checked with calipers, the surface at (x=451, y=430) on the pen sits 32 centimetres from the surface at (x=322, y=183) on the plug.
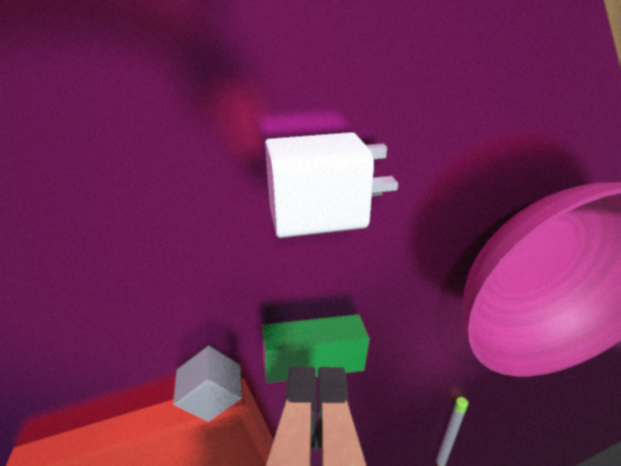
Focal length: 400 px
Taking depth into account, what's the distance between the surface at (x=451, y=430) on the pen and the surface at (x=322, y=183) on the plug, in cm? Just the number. 32
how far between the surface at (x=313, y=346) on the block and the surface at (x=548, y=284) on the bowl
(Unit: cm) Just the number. 18.9
